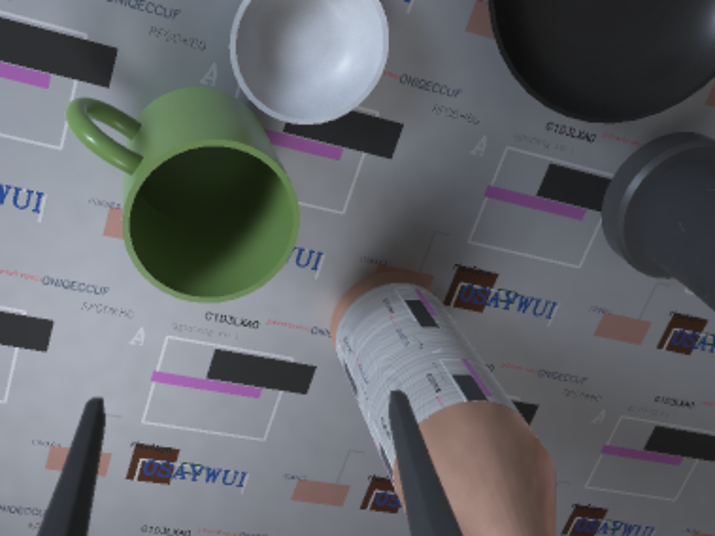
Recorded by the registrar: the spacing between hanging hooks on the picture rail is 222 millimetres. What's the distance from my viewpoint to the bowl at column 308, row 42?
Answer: About 426 millimetres from the camera.
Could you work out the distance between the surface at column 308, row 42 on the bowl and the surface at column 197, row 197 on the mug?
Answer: About 103 millimetres.
